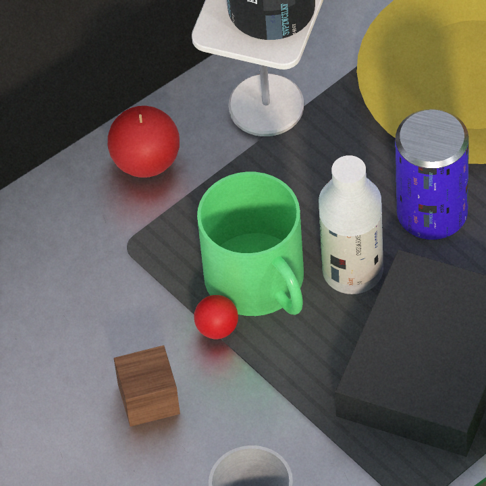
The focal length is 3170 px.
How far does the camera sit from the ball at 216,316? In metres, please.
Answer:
2.83 m.
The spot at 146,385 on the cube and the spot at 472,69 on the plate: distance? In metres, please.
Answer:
0.48 m.
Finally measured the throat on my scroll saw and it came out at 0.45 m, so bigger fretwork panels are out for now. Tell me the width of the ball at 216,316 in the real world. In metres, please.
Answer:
0.04 m.
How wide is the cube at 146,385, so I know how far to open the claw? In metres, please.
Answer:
0.05 m.
